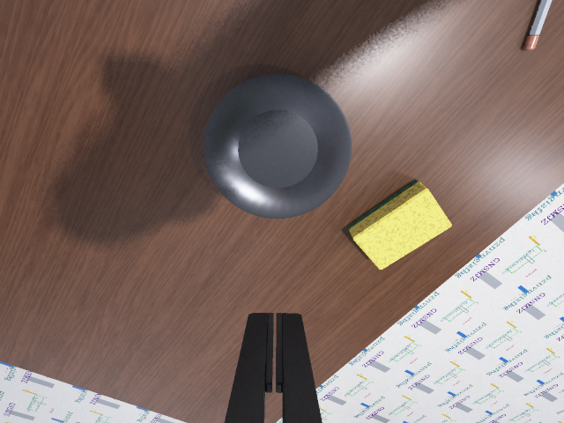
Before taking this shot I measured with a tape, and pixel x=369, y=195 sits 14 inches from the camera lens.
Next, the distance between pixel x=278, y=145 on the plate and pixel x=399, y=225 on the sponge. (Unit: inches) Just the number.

6.4

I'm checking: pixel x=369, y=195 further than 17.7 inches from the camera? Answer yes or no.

No.

